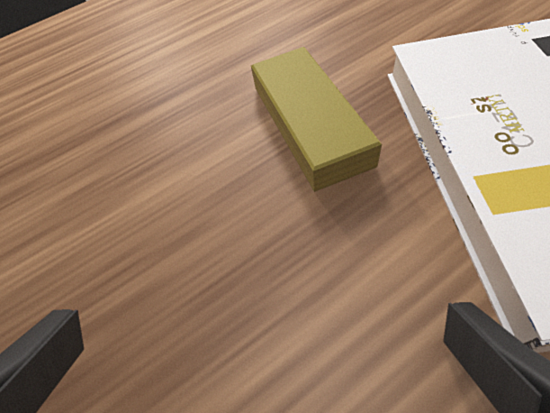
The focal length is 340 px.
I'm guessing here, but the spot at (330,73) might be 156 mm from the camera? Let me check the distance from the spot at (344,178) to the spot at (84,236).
113 mm.
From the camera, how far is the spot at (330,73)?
184 mm.
